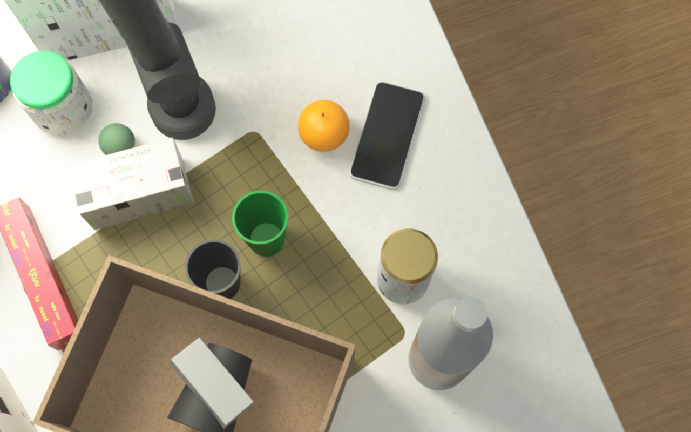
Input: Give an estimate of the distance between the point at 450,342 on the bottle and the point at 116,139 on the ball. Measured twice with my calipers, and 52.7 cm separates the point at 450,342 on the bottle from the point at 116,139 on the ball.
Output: 52.7 cm.
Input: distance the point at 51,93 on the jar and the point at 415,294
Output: Around 51.5 cm.
